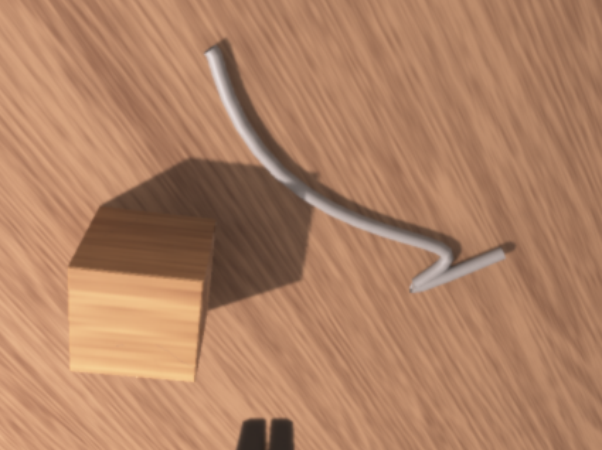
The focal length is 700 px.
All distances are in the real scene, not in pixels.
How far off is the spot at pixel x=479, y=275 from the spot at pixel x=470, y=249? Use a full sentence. From the spot at pixel x=470, y=249 to the spot at pixel x=479, y=275 it is 1.4cm.
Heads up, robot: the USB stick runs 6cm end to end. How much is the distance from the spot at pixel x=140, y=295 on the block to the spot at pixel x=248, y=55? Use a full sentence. The straight-line distance between the spot at pixel x=140, y=295 on the block and the spot at pixel x=248, y=55 is 9.5cm.
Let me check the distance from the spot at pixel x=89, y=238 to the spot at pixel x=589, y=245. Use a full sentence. As the crow flies, the spot at pixel x=89, y=238 to the spot at pixel x=589, y=245 is 20.6cm.
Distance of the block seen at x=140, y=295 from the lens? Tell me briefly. The depth of the block seen at x=140, y=295 is 24.9cm.
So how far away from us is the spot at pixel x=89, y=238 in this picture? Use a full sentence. The z-distance from the camera to the spot at pixel x=89, y=238 is 26.2cm.
